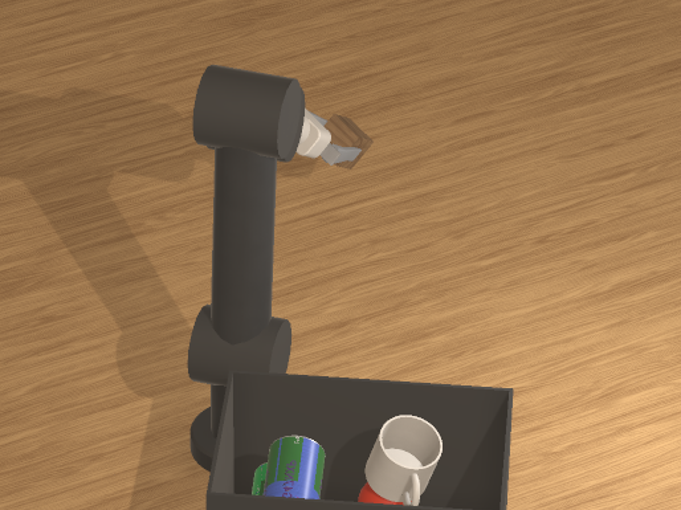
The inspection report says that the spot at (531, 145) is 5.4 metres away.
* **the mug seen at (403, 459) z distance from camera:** 4.51 metres
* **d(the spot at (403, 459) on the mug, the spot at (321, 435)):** 0.14 metres
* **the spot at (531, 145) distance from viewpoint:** 5.4 metres
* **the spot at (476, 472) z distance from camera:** 4.61 metres
